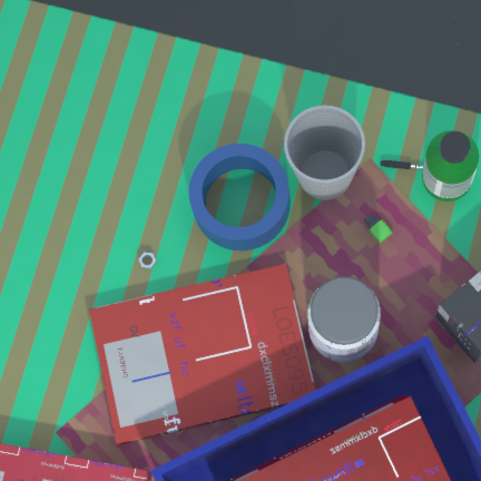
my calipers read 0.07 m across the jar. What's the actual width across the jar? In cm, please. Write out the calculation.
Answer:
True size ≈ 7.0 cm (from the question)
There's nothing to calculate: the width is 7.0 cm.
